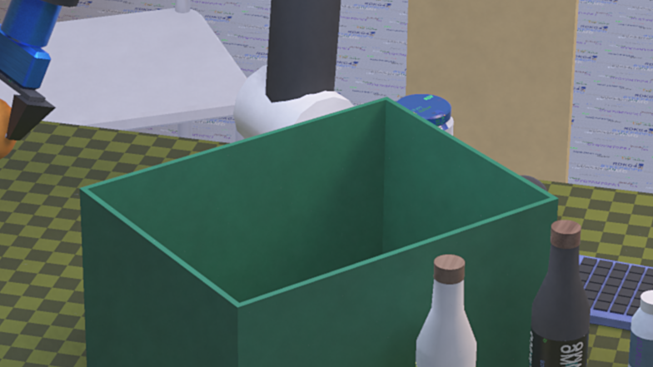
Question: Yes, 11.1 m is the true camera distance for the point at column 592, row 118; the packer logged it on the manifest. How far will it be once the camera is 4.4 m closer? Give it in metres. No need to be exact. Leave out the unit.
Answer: 6.7

